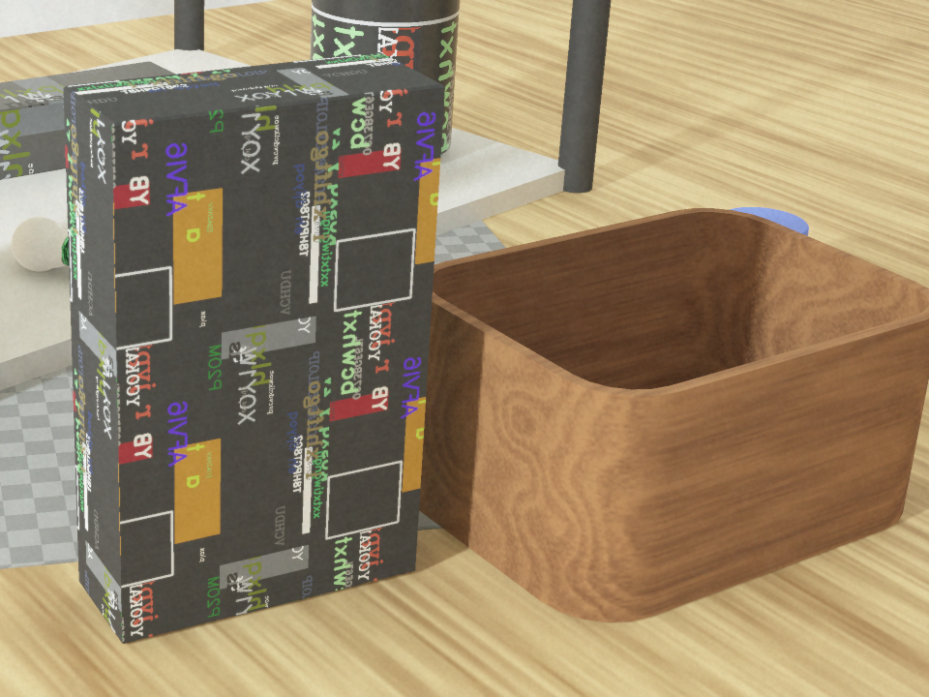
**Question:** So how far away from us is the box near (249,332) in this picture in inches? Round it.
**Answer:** 20 inches

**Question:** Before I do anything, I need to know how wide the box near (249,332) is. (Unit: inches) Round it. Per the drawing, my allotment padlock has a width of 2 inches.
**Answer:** 4 inches

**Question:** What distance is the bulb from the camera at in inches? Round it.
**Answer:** 30 inches

